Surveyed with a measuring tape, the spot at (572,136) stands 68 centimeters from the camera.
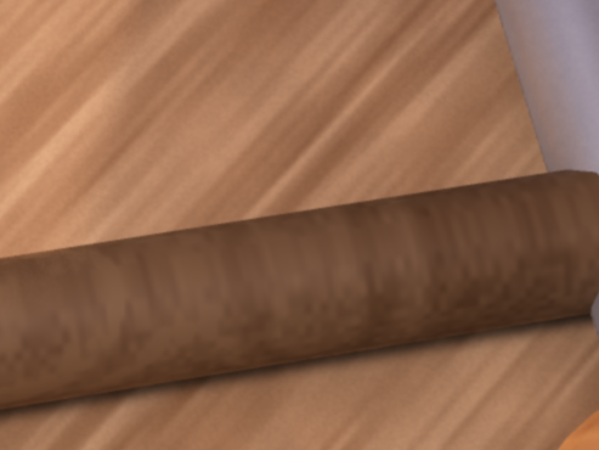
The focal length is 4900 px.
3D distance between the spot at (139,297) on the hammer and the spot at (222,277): 1.2 centimeters.
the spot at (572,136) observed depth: 68 centimeters.
